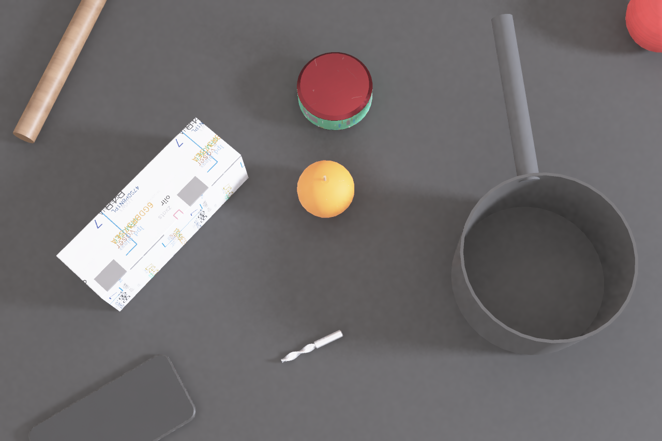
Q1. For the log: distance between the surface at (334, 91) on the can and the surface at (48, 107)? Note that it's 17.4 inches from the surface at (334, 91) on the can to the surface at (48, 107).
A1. I get 17.4 inches.

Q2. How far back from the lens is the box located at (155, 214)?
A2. That's 44.4 inches.

